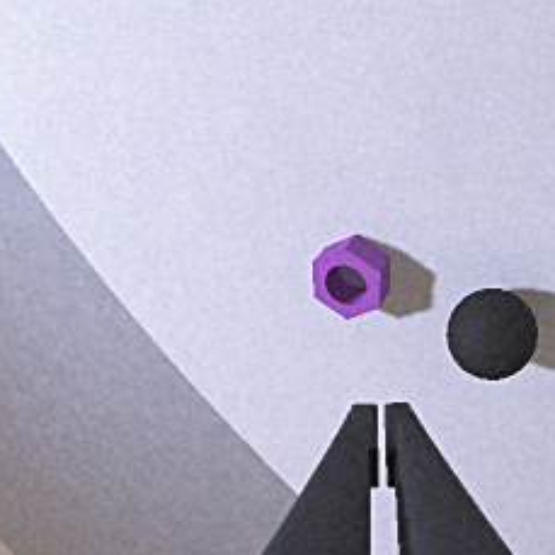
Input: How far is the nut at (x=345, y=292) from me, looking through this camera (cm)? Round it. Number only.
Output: 27
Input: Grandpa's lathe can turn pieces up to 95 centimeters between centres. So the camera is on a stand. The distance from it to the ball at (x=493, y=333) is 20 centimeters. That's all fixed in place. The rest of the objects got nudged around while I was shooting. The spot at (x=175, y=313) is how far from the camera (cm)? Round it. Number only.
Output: 32
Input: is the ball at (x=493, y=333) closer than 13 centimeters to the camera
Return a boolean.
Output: False
